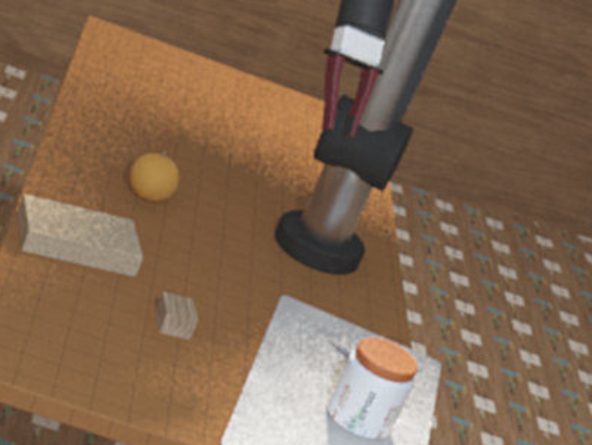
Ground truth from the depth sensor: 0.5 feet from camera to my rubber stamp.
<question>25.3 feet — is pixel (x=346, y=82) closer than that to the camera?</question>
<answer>Yes</answer>
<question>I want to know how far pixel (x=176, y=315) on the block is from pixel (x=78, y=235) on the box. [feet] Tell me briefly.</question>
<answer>Around 0.6 feet.</answer>
